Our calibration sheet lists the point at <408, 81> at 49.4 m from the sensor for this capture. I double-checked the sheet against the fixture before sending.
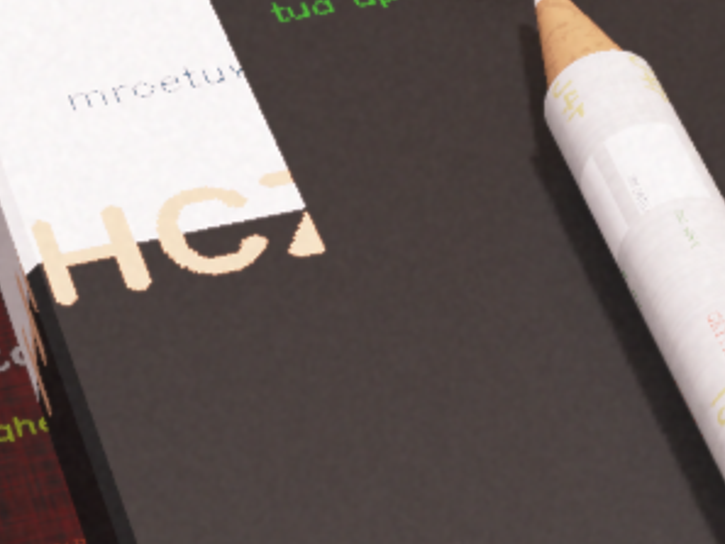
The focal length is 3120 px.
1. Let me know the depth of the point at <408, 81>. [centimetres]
49.4 m can't be right. It looks like about 49.4 centimetres.
